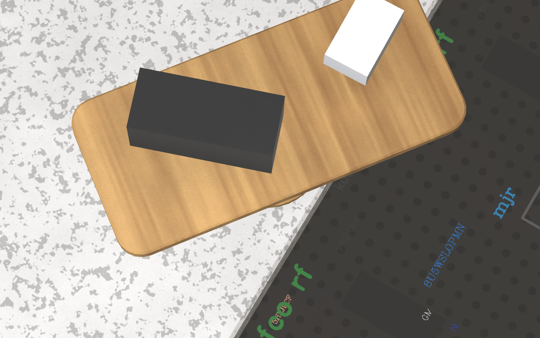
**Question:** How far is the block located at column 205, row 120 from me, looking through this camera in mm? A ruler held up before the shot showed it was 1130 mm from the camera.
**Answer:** 1130 mm

